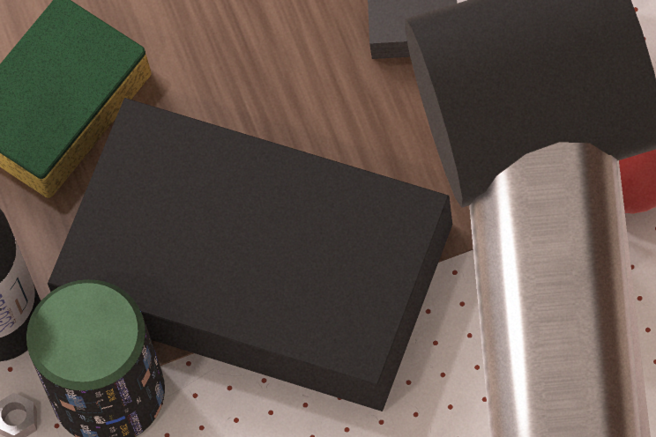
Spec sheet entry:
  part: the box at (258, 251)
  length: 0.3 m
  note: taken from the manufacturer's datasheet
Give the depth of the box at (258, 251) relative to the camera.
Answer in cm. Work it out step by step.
Real size ~ 30.0 cm (from the question)
Edge pixels: (82, 200), (422, 305)
Apparent size = sqrt((422 - 82)**2 + (305 - 200)**2) = 356 px
Focal length ~ 3570 px
Distance from the camera = focal length * real size / apparent size = 3570 * 30.0 / 356 = 300.8 cm
